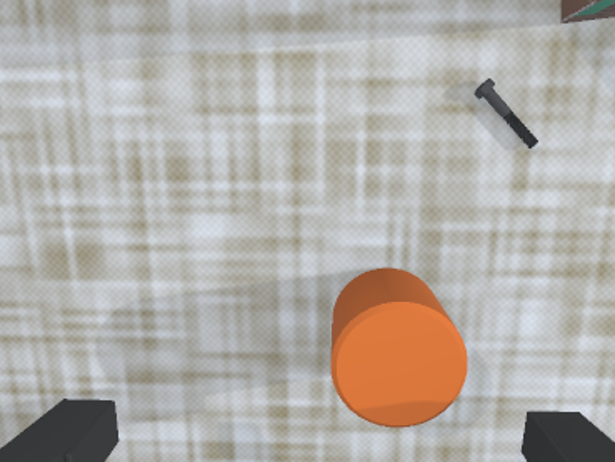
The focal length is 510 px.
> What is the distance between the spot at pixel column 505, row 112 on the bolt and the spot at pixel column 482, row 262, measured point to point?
Looks like 4cm.
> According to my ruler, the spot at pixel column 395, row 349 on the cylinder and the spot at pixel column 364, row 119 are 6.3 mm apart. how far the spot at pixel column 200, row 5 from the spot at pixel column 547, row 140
Straight line: 9.7cm.
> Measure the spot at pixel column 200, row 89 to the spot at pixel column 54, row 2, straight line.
Roughly 4.2cm in a straight line.
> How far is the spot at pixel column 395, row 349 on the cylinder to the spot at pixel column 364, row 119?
I think there's been a mix-up: it looks like 6.3cm, not 6.3 mm.
